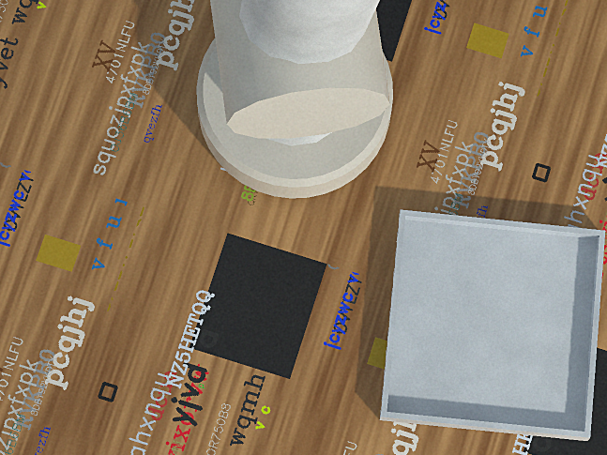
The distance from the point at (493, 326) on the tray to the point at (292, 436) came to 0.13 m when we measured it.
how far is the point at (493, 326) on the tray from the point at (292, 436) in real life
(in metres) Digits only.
0.13
